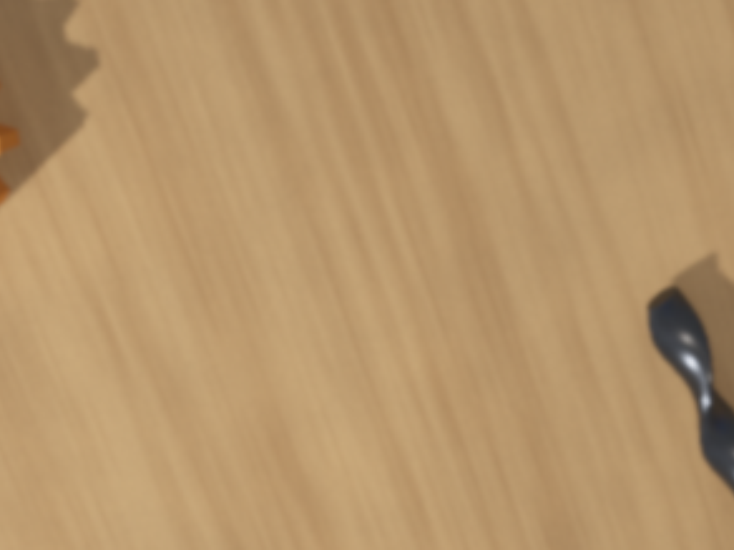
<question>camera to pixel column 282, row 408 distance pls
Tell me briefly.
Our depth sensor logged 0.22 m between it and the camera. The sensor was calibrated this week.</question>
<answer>That's 0.22 m.</answer>
